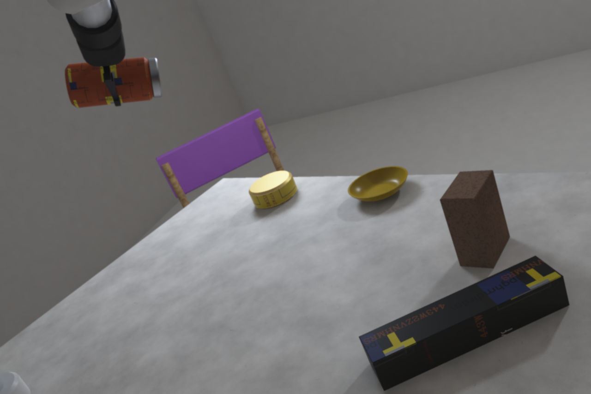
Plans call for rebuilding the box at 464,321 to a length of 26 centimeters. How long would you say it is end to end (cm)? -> 19.4 cm
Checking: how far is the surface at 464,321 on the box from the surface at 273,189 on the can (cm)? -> 51.5 cm
